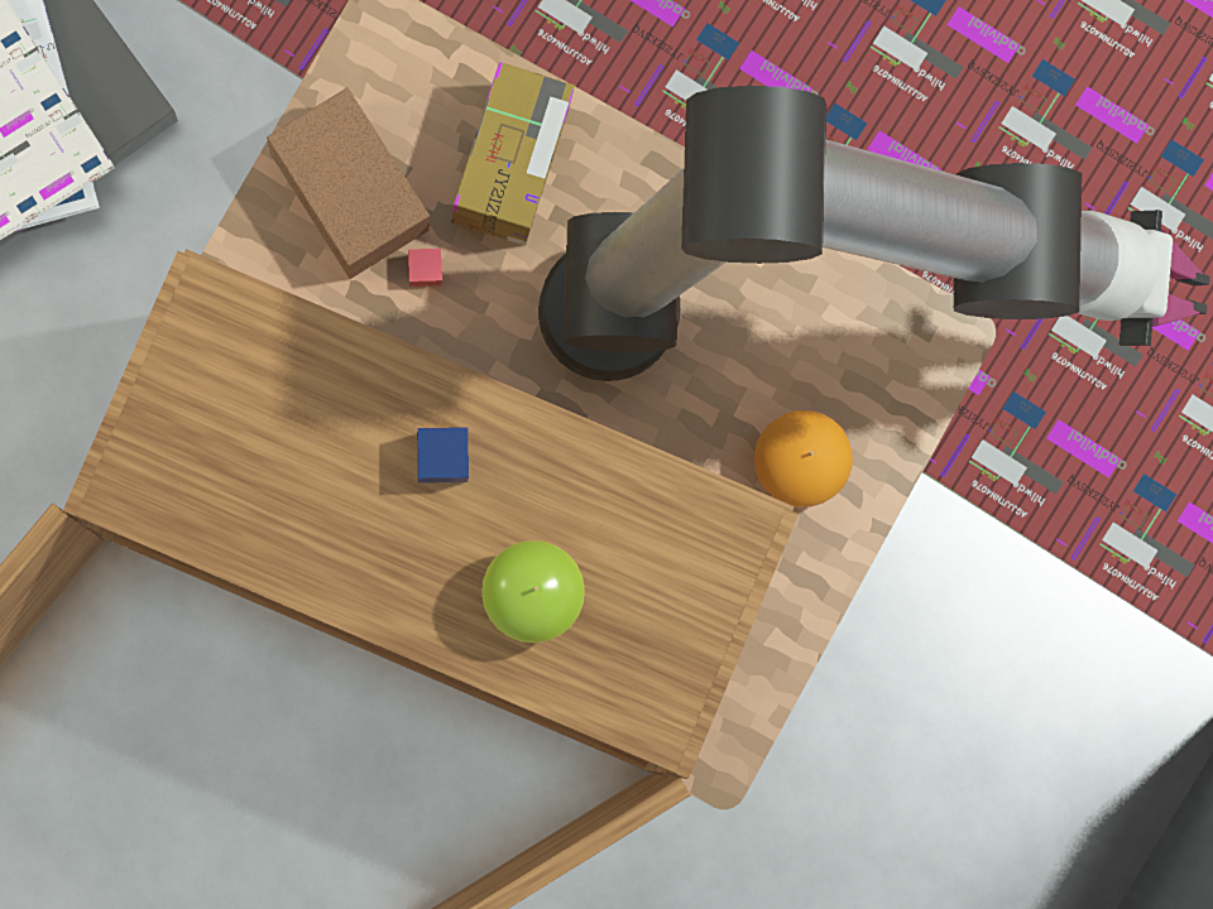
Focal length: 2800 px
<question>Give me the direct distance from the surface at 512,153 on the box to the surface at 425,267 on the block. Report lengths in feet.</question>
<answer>The distance from the surface at 512,153 on the box to the surface at 425,267 on the block is 0.4 ft.</answer>
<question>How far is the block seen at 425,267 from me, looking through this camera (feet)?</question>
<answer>The distance from the camera to the block seen at 425,267 is 7.2 ft.</answer>
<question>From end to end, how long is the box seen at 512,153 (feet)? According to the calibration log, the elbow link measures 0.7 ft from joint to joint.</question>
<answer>The overall length of the box seen at 512,153 works out to 0.4 ft.</answer>
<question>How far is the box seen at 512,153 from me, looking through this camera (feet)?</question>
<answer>The camera is separated from the box seen at 512,153 by 7 ft.</answer>
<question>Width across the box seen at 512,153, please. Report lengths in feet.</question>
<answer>The box seen at 512,153 measures 0.2 ft across.</answer>
